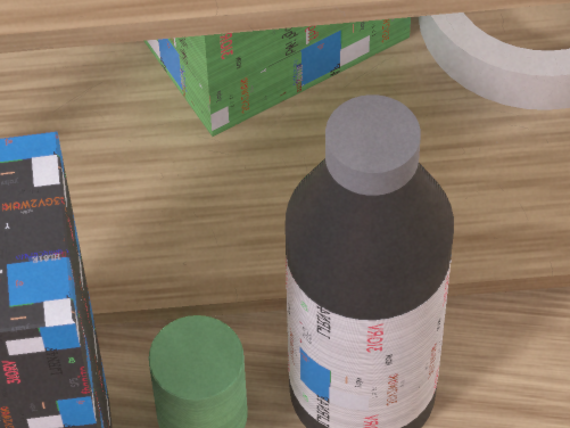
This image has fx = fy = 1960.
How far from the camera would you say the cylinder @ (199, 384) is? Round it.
The depth is 72 cm.
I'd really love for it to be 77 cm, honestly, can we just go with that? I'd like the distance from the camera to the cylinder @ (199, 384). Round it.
Looks like 72 cm.
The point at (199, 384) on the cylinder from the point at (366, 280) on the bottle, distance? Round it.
roughly 10 cm
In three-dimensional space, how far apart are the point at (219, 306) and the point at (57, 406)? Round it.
I'd say 17 cm.
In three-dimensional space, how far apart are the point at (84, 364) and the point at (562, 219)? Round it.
roughly 27 cm
